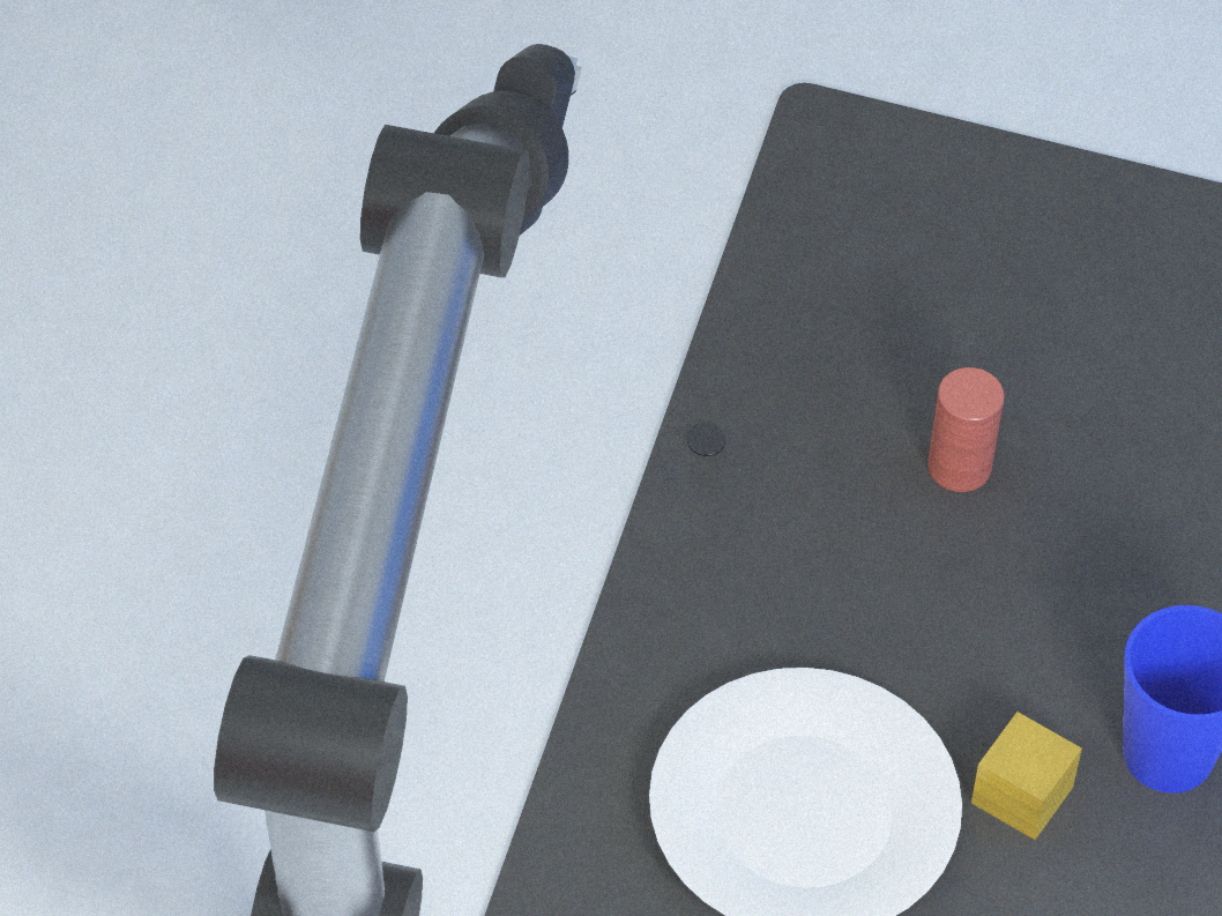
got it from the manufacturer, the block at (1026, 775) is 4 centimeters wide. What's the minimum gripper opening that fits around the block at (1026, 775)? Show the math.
Actual size = 4.0 cm (as stated)
There's nothing to calculate: the width is 4.0 cm.
